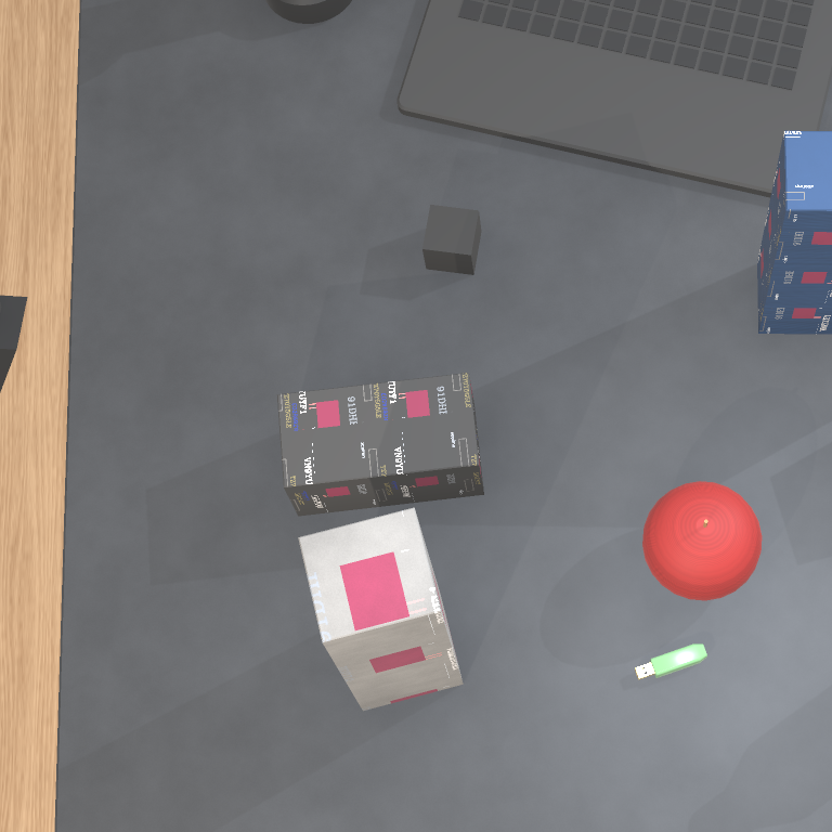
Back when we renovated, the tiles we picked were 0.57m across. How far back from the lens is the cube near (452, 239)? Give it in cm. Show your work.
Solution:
Real size: about 4.0 cm
Endpoints: (425, 236), (479, 243)
Size in pixels = sqrt((479 - 425)^2 + (243 - 236)^2) = 54 px
Focal length: about 1910 px
Distance = focal length * real size / size in pixels = 1910 * 4.0 / 54 = 141.5 cm
